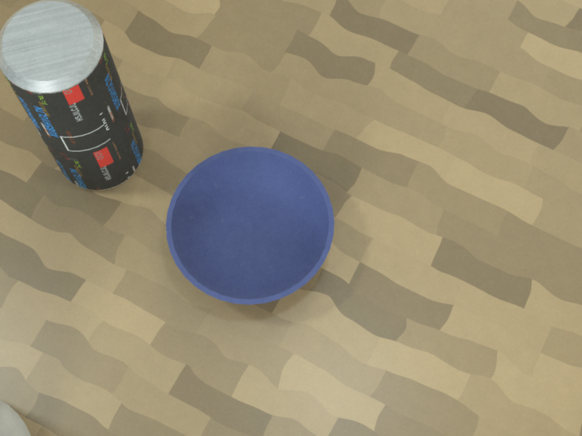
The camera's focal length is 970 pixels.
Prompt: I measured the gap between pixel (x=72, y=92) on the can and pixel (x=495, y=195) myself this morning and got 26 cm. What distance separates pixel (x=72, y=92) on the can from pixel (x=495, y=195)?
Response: 26 cm

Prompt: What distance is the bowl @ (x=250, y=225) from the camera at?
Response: 57.7 cm

